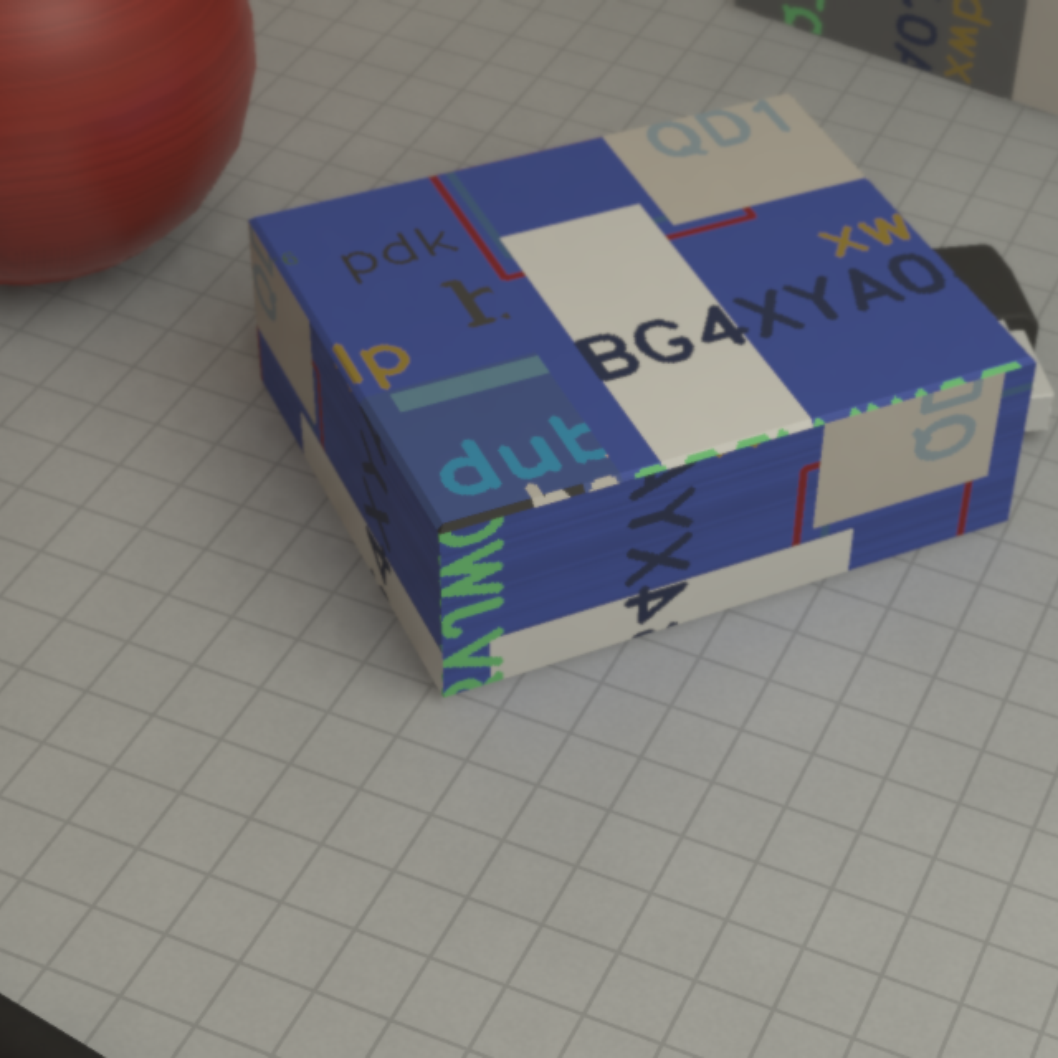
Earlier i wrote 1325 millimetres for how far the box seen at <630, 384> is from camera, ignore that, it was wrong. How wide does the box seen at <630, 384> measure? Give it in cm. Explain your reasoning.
Distance ≈ 33.8 cm
Opposite edges: (313, 468), (949, 269)
Span in pixels = √((949 − 313)² + (468 − 269)²) = 666 px
Focal length ≈ 2510 px
Physical span = distance × span in pixels / focal length = 33.8 × 666 / 2510 = 9.0 cm
